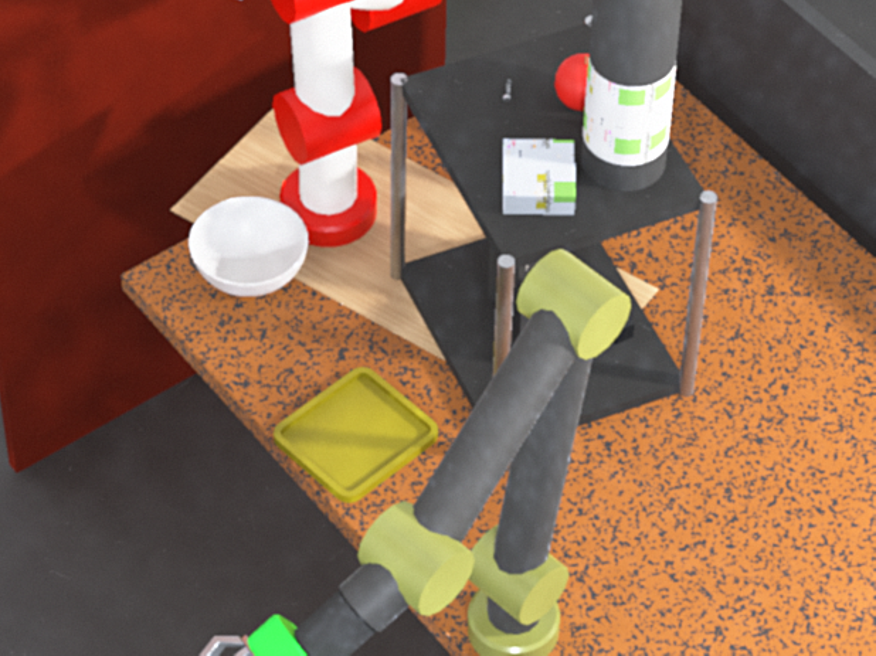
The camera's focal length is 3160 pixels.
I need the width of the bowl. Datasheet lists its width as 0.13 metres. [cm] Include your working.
True span ~ 13.0 cm (as stated)
Answer: 13.0 cm
